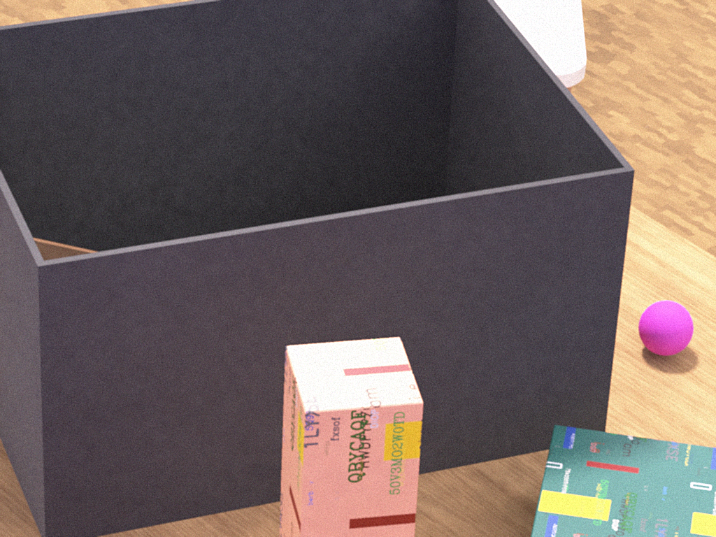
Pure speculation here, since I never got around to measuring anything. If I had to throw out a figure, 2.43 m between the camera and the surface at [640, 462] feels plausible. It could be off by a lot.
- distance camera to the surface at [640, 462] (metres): 1.83
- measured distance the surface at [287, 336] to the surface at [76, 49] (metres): 0.31
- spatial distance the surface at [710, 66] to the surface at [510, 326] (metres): 2.4
